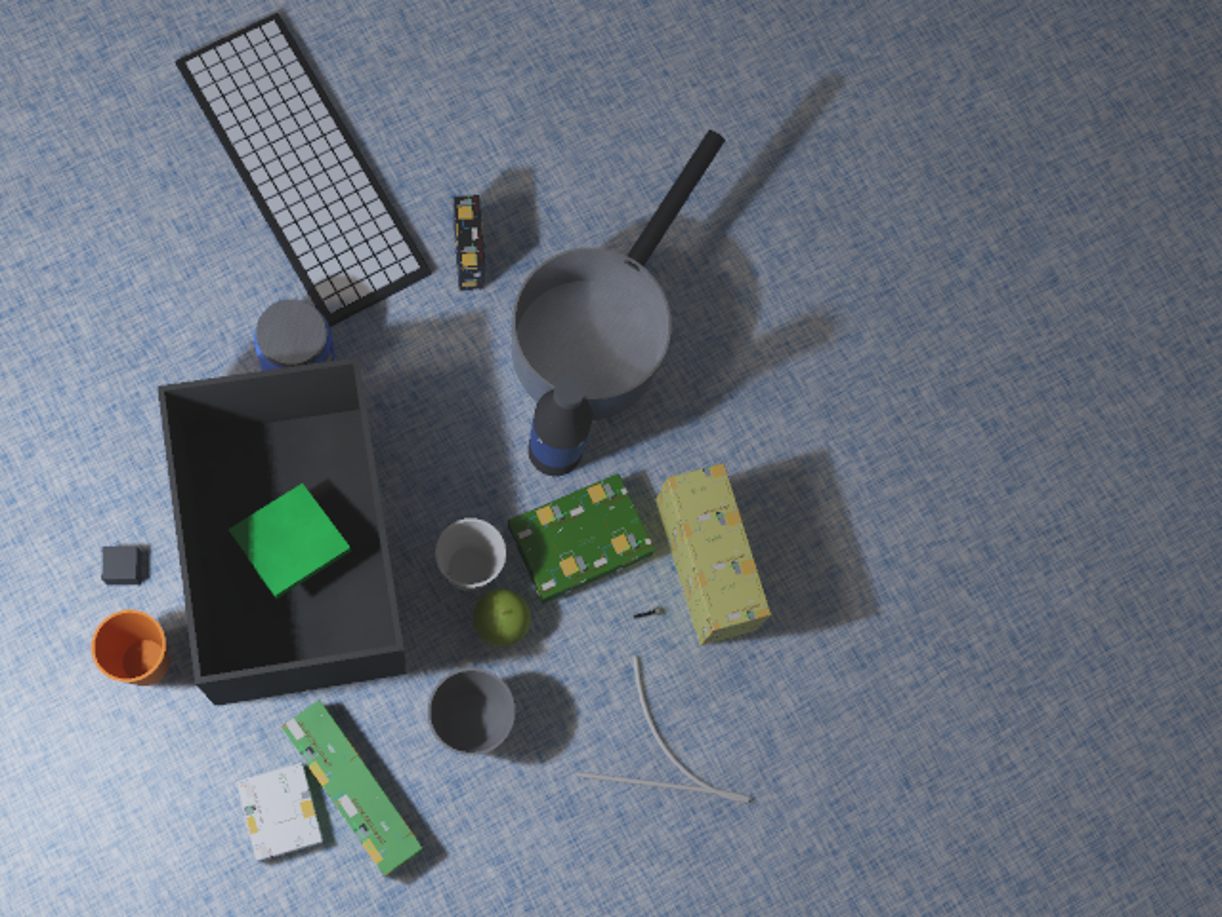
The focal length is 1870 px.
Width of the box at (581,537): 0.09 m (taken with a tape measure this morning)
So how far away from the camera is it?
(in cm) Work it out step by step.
Physical size = 9.0 cm (your figure)
Edges: (563, 498), (598, 578)
Apparent size = √((598 − 563)² + (578 − 498)²) = 87 px
Distance from the camera = focal length × physical size ÷ apparent size = 1870 × 9.0 ÷ 87 = 193.4 cm
